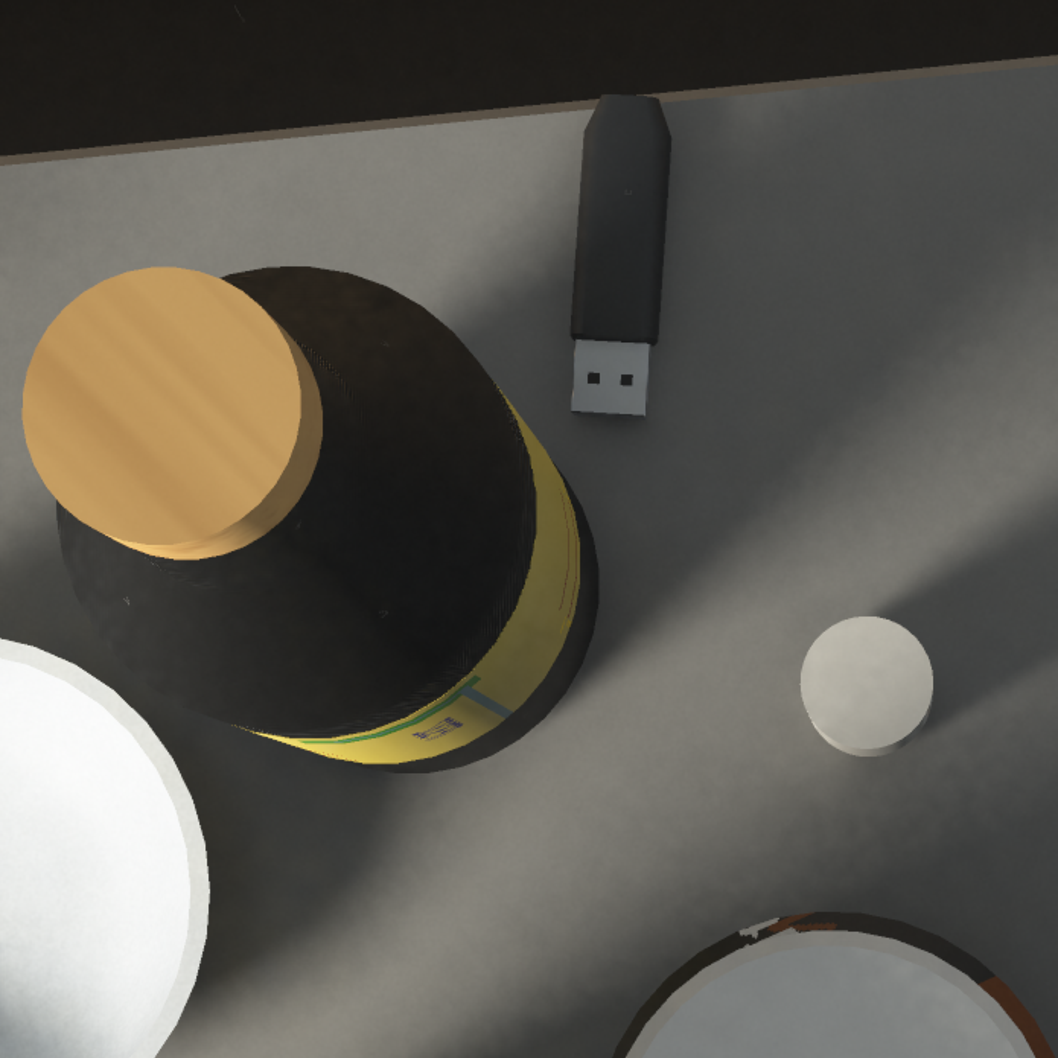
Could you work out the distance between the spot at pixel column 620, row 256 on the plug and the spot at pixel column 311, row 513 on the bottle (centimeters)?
20.4 centimeters
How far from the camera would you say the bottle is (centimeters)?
48.6 centimeters
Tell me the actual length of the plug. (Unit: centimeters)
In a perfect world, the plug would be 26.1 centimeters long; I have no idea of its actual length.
5.2 centimeters
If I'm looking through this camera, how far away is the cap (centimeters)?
65.6 centimeters
